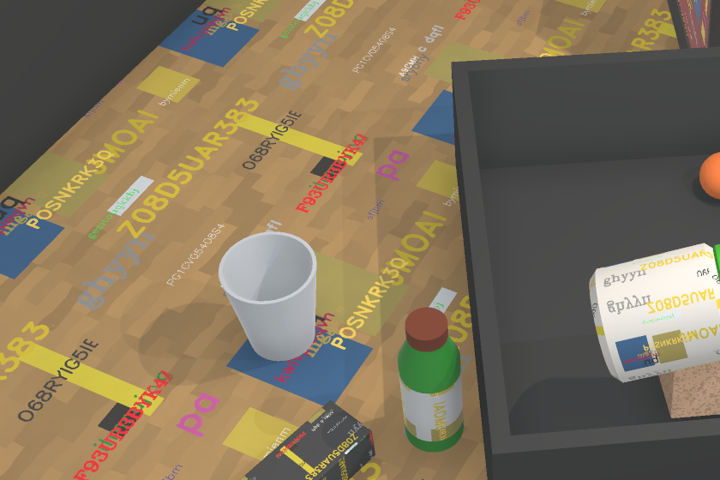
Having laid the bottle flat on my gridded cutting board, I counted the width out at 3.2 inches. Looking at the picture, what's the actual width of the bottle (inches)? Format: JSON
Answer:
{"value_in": 3.2}
